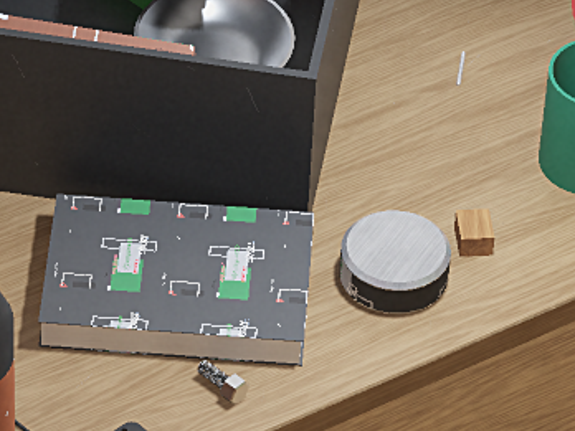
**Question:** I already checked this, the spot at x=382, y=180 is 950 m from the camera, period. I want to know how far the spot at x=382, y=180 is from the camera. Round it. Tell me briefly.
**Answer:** About 3.3 m, going by the photo. Is 950 m a typo?

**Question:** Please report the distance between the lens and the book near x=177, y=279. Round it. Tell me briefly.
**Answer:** 3.1 m or so.

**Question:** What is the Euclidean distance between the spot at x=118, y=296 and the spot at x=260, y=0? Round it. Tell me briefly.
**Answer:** My estimate is 0.4 m.

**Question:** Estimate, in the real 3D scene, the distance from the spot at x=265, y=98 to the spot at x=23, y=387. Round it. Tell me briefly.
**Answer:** Just about 0.3 m.

